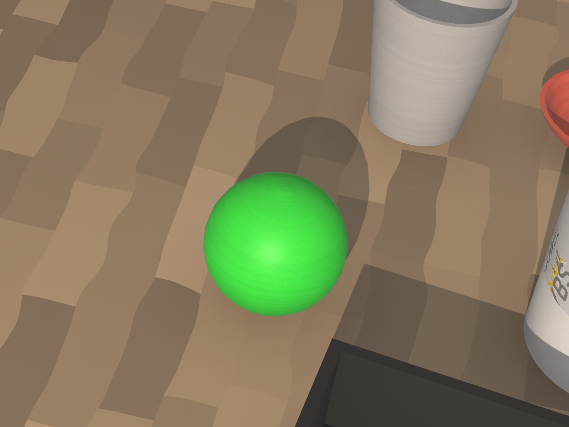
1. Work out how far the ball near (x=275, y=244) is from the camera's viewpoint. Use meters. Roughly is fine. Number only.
0.67
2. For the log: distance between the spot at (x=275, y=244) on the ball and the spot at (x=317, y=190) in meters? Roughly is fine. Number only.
0.04
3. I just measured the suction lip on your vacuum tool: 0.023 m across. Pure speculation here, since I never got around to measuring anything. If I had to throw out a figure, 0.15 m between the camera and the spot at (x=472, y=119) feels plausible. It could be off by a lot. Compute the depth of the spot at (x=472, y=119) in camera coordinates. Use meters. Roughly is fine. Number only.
0.85
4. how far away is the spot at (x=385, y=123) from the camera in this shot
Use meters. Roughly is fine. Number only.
0.82
